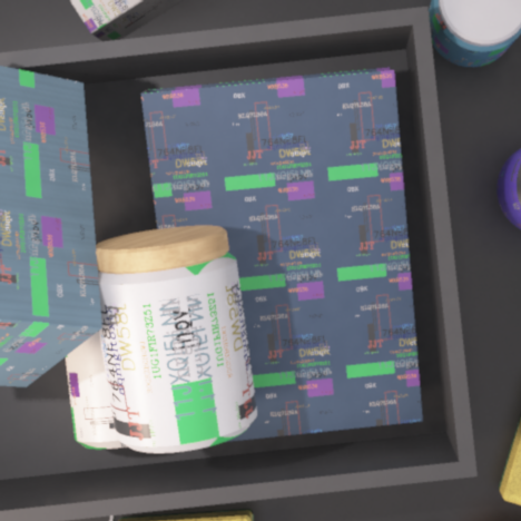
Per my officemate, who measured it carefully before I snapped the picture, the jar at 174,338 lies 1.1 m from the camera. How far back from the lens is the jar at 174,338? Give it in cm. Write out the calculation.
Depth = 110.0 cm (as stated)
No estimate is needed, so the answer is 110.0 cm.
